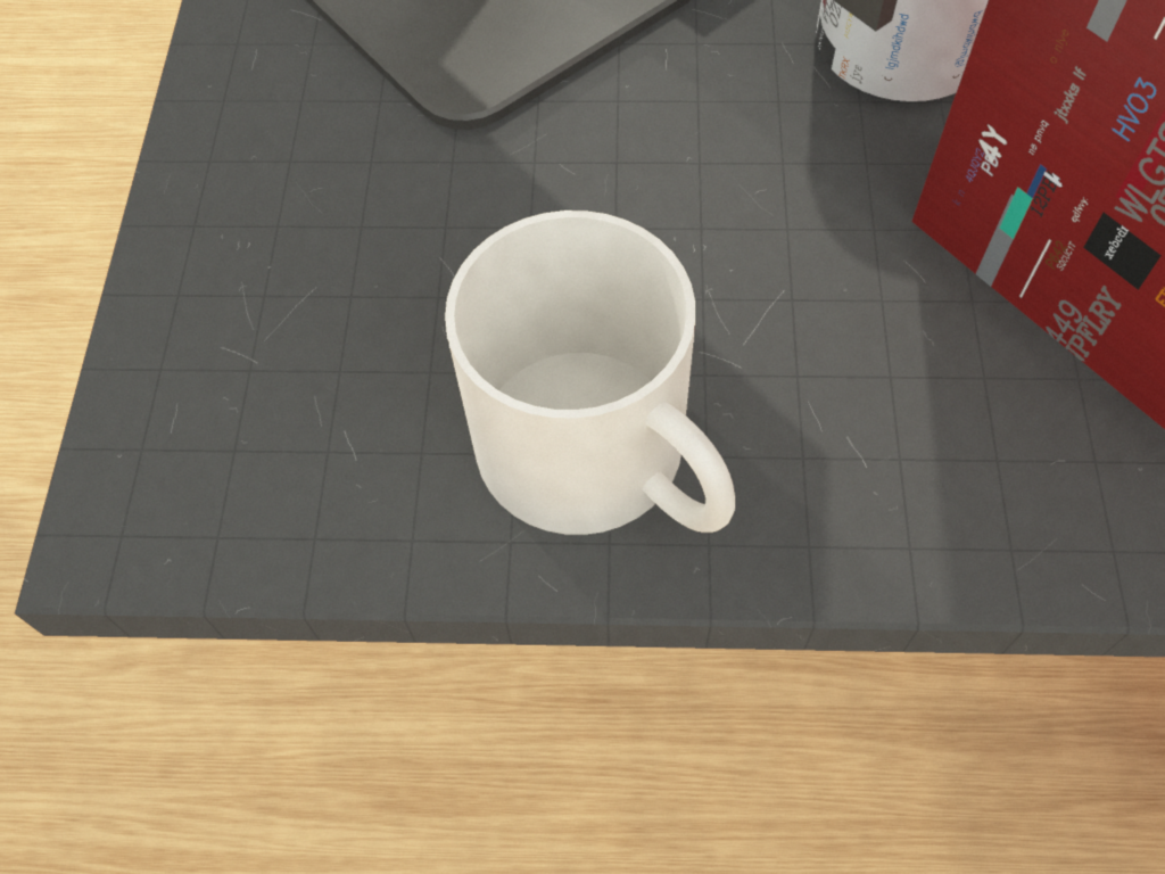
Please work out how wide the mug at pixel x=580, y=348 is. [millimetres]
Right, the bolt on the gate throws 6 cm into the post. 79 mm
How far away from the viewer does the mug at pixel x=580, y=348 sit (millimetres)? 483 mm
